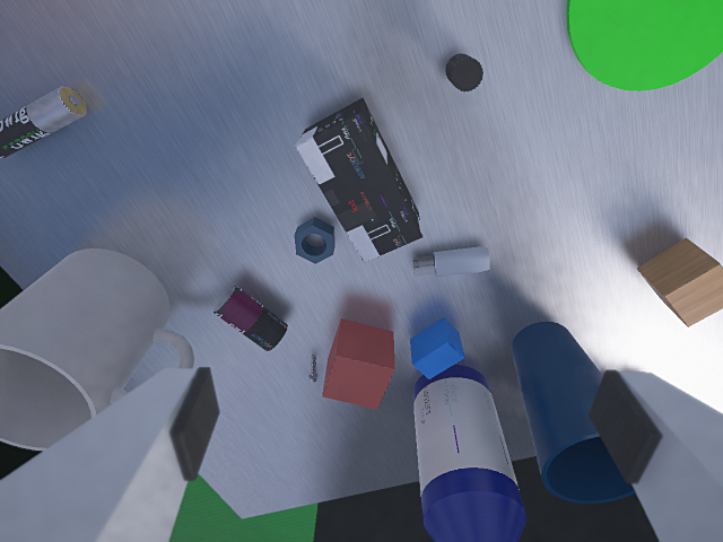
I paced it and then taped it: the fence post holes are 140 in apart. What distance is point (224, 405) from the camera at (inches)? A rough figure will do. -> Approx. 16 in.
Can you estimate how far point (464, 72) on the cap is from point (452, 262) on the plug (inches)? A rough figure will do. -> Approx. 5 in.
